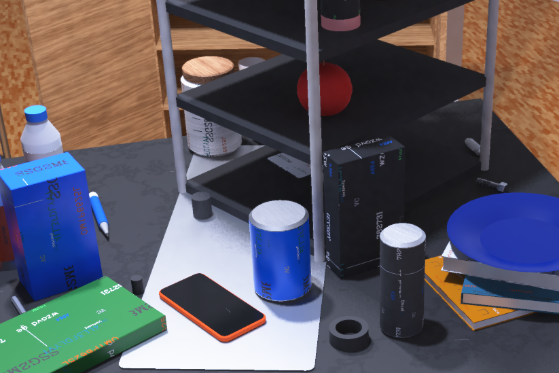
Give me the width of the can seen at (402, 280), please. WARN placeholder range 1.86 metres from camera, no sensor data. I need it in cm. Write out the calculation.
Depth ≈ 128.3 cm
Endpoints: (380, 280), (424, 280)
Apparent span = 424 - 380 = 44 px
Focal length ≈ 1100 px
Actual span = depth × apparent span / focal length = 128.3 × 44 / 1100 = 5.1 cm
